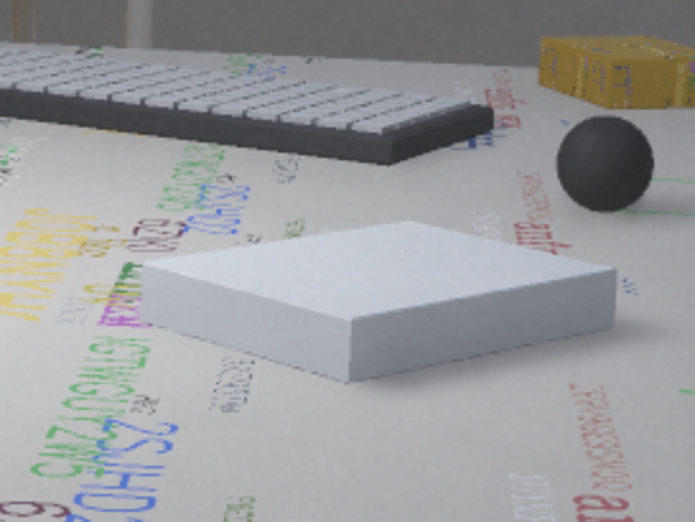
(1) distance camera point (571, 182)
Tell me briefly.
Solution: The distance between the lens and point (571, 182) is 45.7 in.
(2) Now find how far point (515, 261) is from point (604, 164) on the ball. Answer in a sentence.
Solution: Measured in 3D, the distance from point (604, 164) on the ball to point (515, 261) is 8.1 in.
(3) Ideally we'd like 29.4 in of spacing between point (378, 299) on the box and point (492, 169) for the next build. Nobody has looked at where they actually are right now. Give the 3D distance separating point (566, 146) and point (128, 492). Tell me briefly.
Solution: As the crow flies, point (566, 146) to point (128, 492) is 18.5 in.
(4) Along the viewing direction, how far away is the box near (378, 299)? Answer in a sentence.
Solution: In camera coordinates, the box near (378, 299) has a depth of 34.9 in.
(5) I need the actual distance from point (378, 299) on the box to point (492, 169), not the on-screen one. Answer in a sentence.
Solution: The segment joining point (378, 299) on the box and point (492, 169) has a length of 15.4 in.
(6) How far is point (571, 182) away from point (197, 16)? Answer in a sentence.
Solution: The vector from point (571, 182) to point (197, 16) has a length of 149.9 in.
